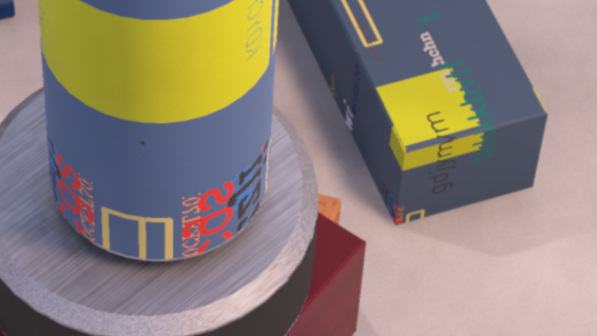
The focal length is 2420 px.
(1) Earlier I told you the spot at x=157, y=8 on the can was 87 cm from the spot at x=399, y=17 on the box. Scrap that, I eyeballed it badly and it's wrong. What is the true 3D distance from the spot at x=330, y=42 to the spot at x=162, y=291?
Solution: Close to 23 cm.
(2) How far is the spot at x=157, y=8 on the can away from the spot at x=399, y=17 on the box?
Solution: approx 28 cm
